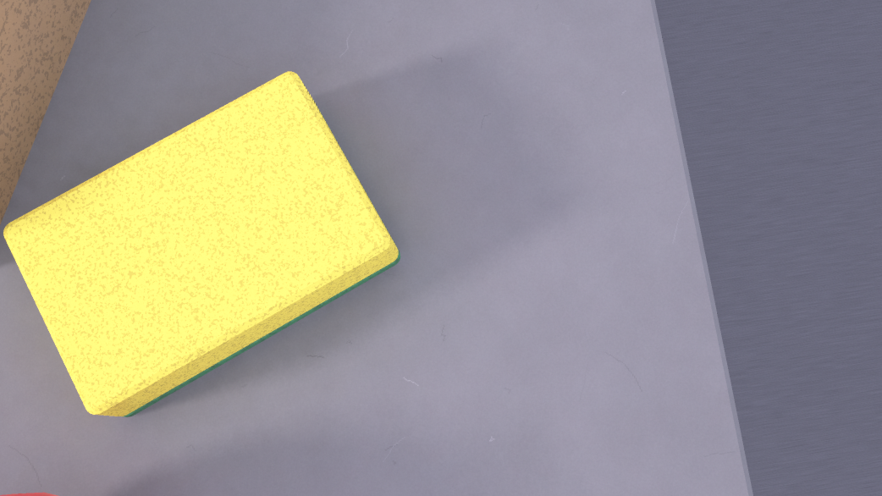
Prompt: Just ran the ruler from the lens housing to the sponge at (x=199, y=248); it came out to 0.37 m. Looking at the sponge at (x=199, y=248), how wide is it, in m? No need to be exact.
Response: 0.08 m

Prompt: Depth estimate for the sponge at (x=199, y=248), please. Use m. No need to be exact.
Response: 0.37 m

